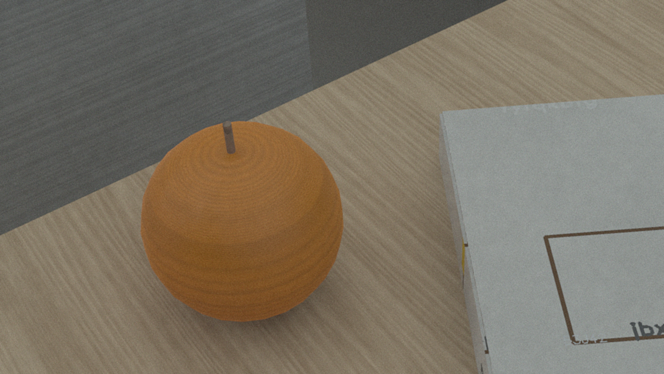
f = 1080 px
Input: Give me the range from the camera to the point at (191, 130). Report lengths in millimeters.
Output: 789 millimeters
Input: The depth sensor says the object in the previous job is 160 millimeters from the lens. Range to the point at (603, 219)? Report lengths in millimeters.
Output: 329 millimeters
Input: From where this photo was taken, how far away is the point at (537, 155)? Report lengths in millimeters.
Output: 352 millimeters
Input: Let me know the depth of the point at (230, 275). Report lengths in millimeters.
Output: 301 millimeters
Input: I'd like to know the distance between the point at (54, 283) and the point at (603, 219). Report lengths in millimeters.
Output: 175 millimeters
